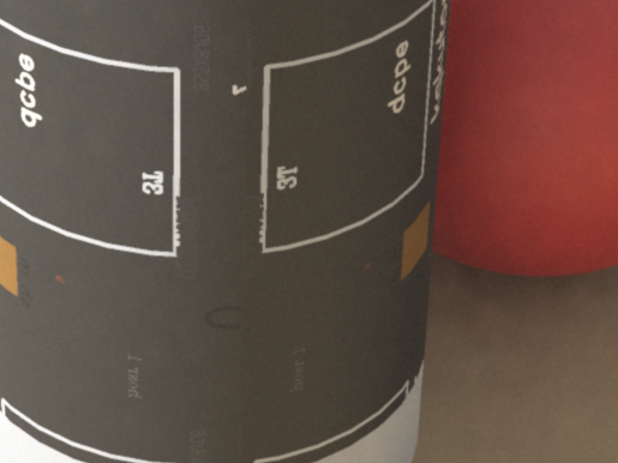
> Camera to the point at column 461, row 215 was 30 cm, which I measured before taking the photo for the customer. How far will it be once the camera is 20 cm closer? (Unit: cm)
10 cm.
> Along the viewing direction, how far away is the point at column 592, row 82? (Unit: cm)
28.8 cm.
